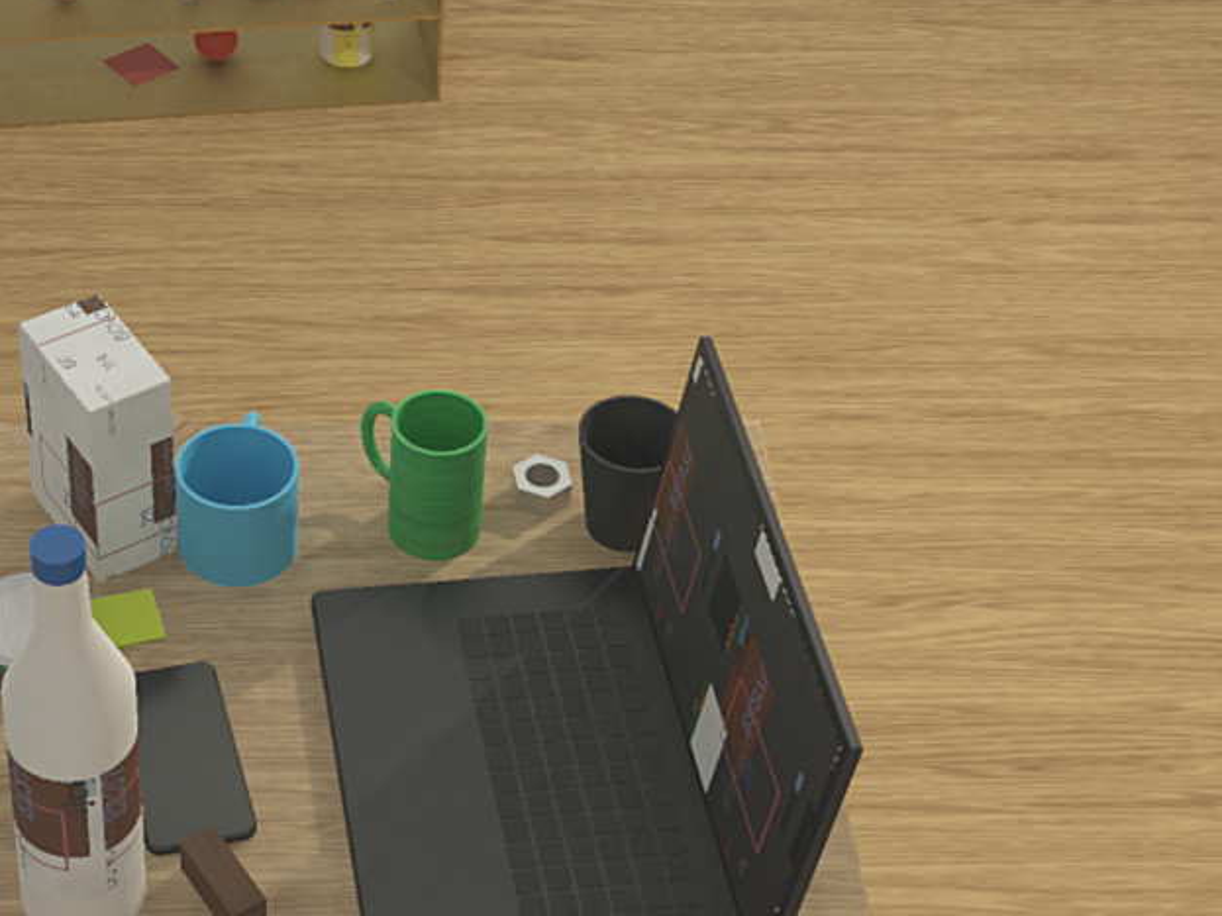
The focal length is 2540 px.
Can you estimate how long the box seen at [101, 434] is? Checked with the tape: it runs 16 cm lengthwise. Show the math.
Real size = 16.0 cm (as stated)
No estimate is needed, so the answer is 16.0 cm.
